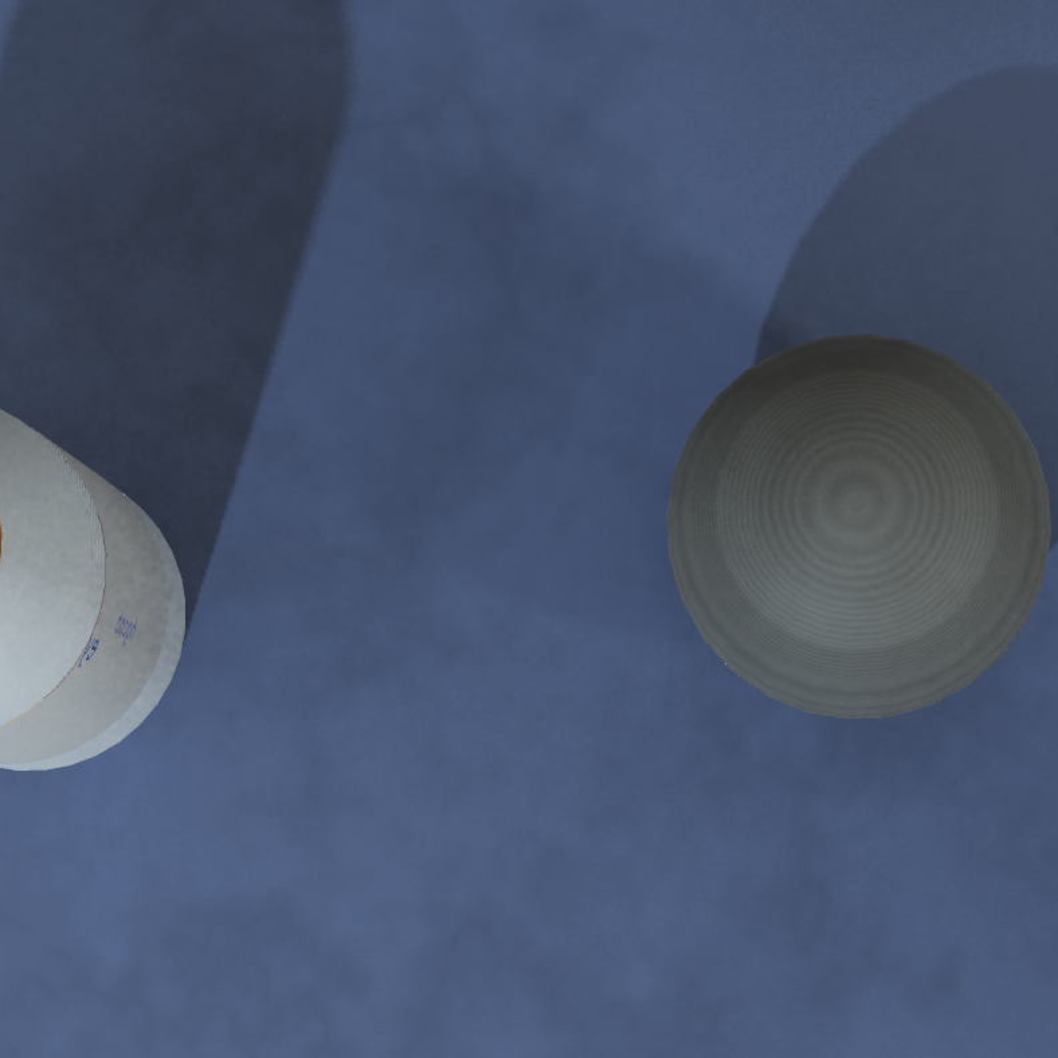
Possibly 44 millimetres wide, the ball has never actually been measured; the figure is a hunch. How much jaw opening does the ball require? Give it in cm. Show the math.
Depth ≈ 58.1 cm
Edge pixels: (671, 495), (1046, 557)
Span in pixels = √((1046 - 671)² + (557 - 495)²) = 380 px
Focal length ≈ 4190 px
Physical span = depth · span in pixels / focal length = 58.1 · 380 / 4190 = 5.3 cm
